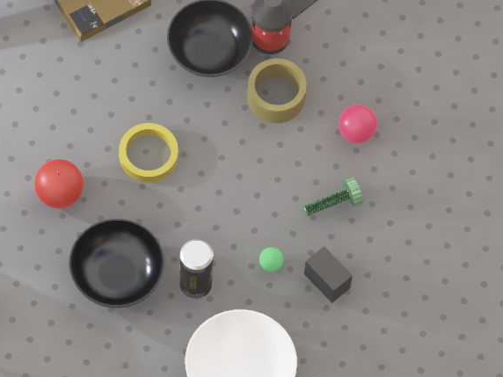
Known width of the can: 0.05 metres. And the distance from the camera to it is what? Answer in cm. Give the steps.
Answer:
Real size = 5.0 cm (as stated)
Edges: (180, 268), (212, 268)
Size in the image = 212 - 180 = 32 px
Focal length ≈ 2990 px
Distance from the camera = focal length * real size / size in the image = 2990 * 5.0 / 32 = 467.2 cm
